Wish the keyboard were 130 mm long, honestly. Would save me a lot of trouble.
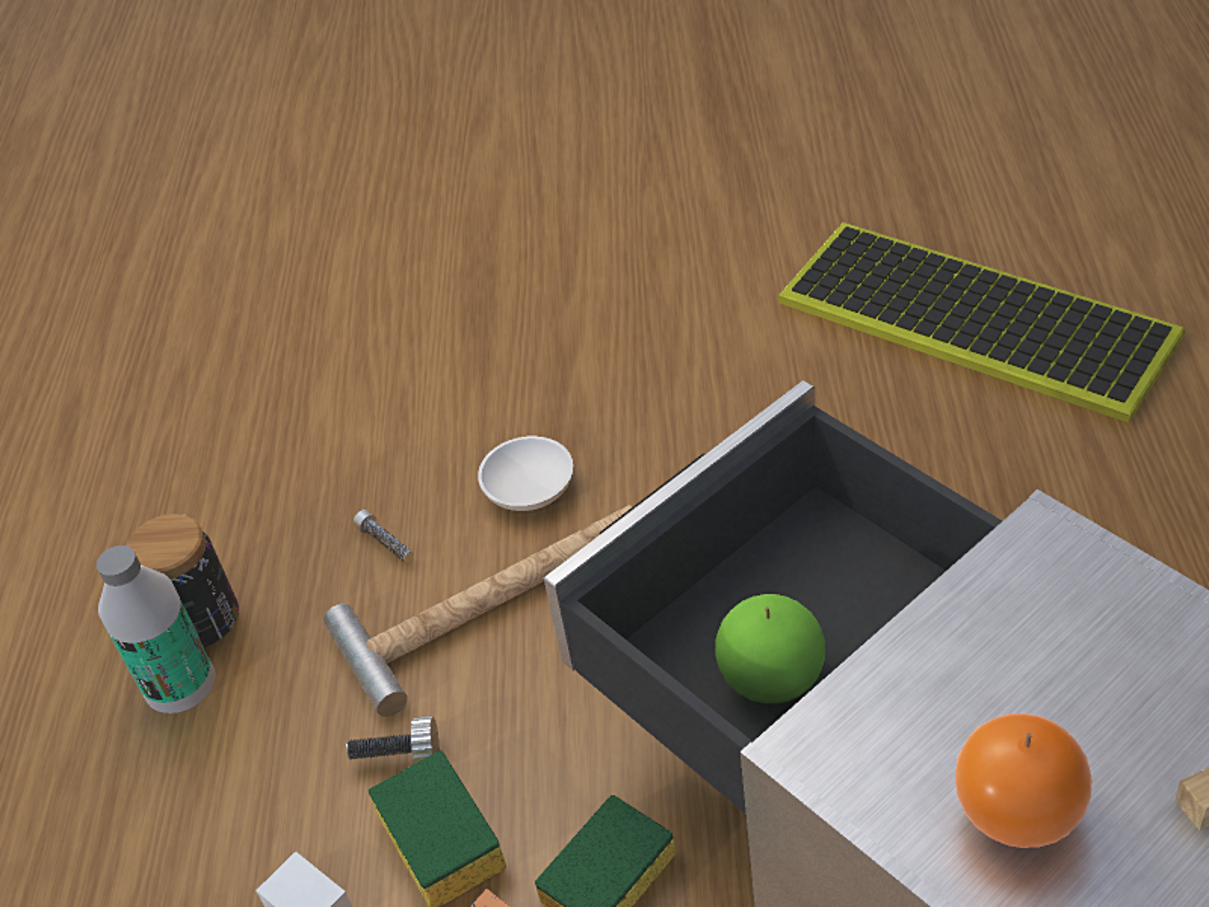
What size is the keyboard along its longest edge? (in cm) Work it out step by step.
Depth ≈ 149.0 cm
Edges: (810, 259), (1158, 375)
Size in pixels = √((1158 - 810)² + (375 - 259)²) = 367 px
Focal length ≈ 1570 px
Physical size = depth · size in pixels / focal length = 149.0 · 367 / 1570 = 34.8 cm
